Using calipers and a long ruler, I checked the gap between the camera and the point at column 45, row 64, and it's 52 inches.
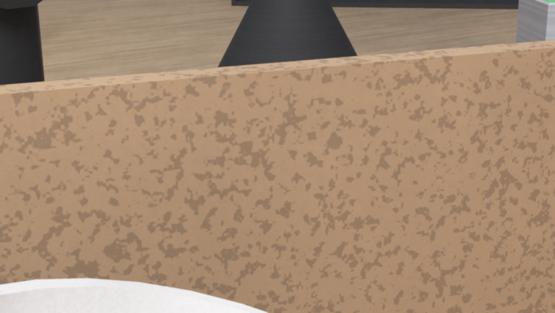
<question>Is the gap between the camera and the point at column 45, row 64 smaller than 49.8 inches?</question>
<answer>no</answer>
